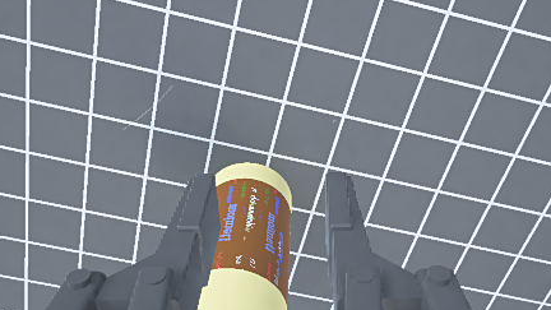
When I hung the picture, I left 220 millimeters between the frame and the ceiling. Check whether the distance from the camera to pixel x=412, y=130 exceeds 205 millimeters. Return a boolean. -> true
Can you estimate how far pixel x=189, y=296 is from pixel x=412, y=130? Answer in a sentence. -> Going straight from pixel x=412, y=130 to pixel x=189, y=296 covers 180 millimeters.
